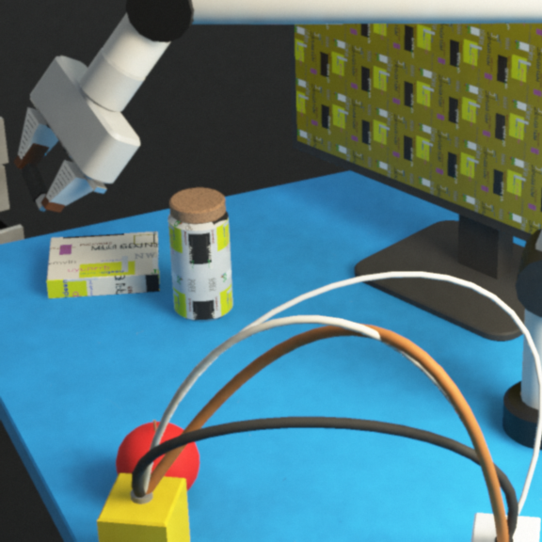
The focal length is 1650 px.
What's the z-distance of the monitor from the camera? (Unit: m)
1.65
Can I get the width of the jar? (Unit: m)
0.06
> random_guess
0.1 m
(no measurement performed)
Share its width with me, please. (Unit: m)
0.06
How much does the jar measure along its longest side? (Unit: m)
0.14
